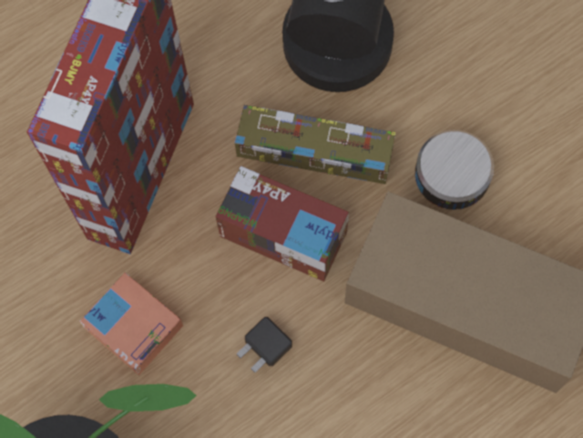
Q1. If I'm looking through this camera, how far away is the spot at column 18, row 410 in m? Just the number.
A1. 1.281

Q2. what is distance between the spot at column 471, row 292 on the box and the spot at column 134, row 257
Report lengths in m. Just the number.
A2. 0.372

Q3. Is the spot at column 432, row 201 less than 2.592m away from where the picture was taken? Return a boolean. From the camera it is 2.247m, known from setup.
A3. true

